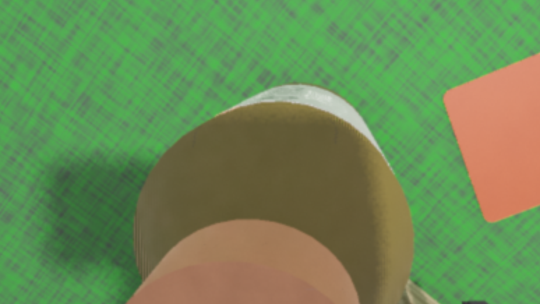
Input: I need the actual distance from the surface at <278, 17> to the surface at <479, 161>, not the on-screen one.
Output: Approx. 3.5 in
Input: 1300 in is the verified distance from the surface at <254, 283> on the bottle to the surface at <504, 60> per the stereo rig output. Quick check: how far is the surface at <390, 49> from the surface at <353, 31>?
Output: Approx. 0.6 in
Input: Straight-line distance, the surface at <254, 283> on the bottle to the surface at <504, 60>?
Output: Roughly 5.8 in. The 1300 in figure must have the wrong number or unit.
